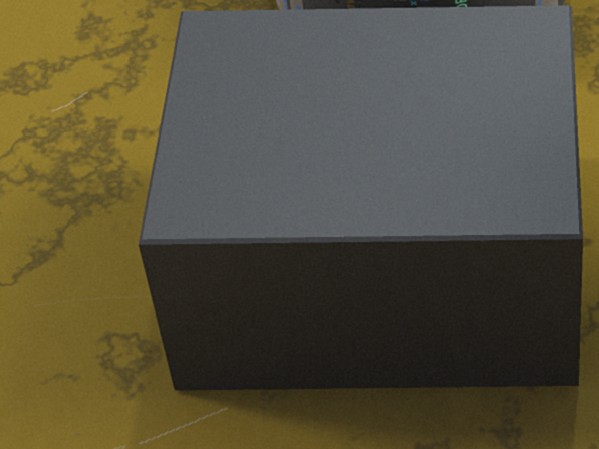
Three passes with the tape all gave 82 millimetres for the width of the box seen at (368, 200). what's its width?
82 millimetres wide.
